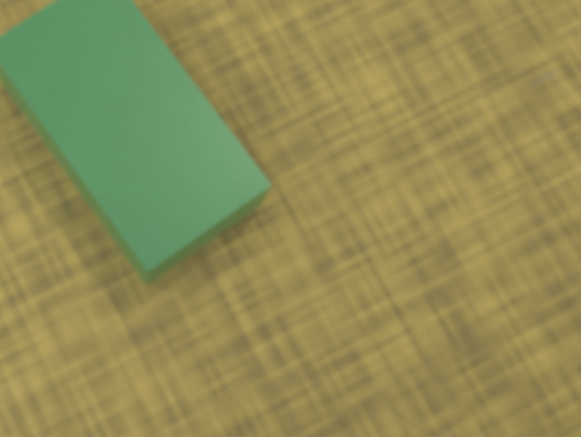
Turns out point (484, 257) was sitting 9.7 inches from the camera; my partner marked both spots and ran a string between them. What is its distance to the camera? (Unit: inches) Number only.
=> 9.7
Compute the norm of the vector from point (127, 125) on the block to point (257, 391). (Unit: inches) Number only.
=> 2.3
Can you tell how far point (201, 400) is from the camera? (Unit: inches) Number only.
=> 9.1
